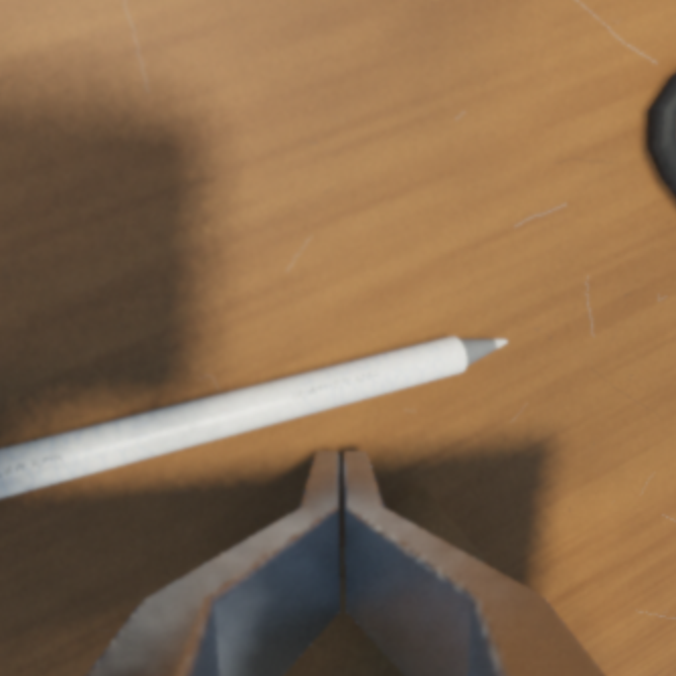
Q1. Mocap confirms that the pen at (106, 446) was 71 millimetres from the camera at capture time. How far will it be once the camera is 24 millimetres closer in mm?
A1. That would be 47 millimetres.

